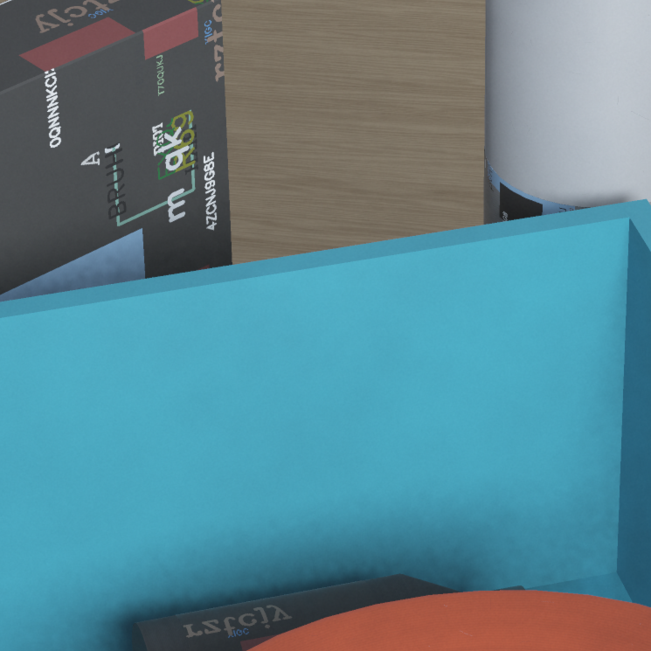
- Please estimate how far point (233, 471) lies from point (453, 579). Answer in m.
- Estimated: 0.11 m.
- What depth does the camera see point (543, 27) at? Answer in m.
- The camera is 1.28 m from point (543, 27).
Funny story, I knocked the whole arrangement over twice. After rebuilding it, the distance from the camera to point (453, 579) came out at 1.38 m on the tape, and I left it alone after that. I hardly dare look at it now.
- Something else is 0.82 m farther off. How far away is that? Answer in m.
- Going by the figure you gave, it's 2.2 m.
